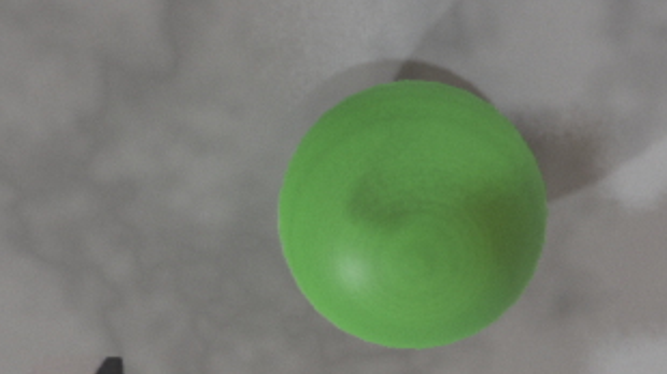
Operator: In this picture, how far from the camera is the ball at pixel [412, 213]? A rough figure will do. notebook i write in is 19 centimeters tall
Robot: ~13 centimeters
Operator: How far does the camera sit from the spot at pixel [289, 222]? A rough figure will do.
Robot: ~14 centimeters
